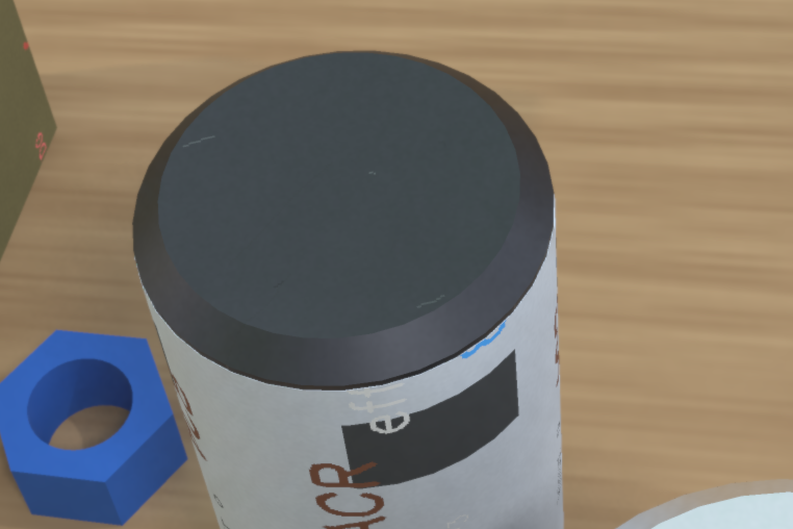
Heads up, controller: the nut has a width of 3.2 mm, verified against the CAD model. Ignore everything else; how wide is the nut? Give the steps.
3.2 mm can't be right, so I'll go by the picture.
Distance from the camera: about 36.1 cm
Edge pixels: (6, 455), (167, 401)
Size in the image = sqrt((167 - 6)^2 + (455 - 401)^2) = 170 px
Focal length: about 1920 px
Physical size = distance from the camera * size in the image / focal length = 36.1 * 170 / 1920 = 3.2 cm
